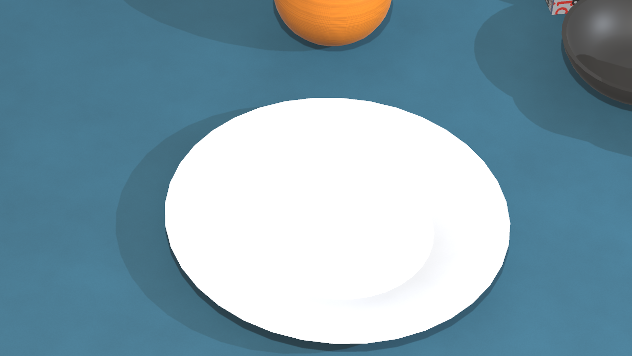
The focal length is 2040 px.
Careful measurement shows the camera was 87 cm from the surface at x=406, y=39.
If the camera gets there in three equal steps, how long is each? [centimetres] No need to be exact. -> 29 cm
